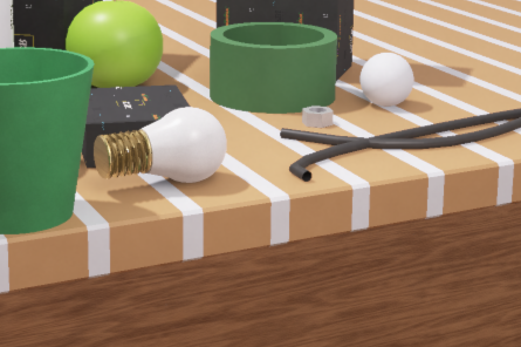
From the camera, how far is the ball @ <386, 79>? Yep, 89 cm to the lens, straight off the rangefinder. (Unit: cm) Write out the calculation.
Distance ≈ 89.0 cm (given)
So the depth is 89.0 cm.
